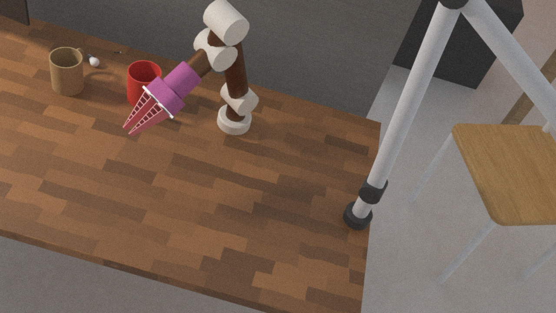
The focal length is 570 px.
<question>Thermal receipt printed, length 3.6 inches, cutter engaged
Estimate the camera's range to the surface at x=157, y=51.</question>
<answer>Depth: 79.3 inches.</answer>
